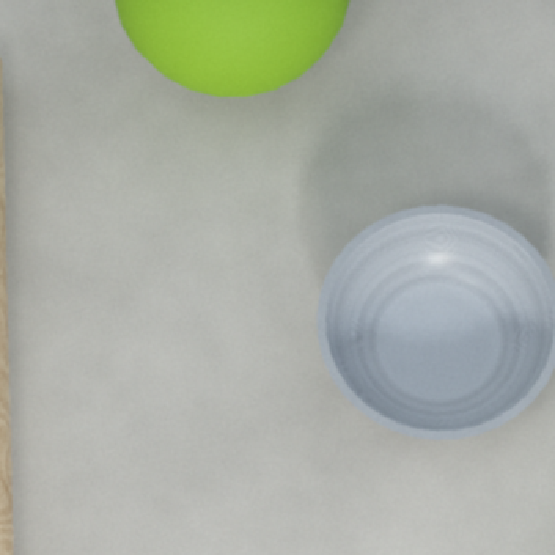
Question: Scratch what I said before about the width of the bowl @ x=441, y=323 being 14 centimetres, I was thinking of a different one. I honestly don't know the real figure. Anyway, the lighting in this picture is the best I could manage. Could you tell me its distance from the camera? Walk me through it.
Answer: Physical size ~ 8.1 cm
Edge pixels: (355, 237), (524, 406)
Size in pixels = sqrt((524 - 355)**2 + (406 - 237)**2) = 239 px
Focal length ~ 3530 px
Distance = focal length * physical size / size in pixels = 3530 * 8.1 / 239 = 119.6 cm
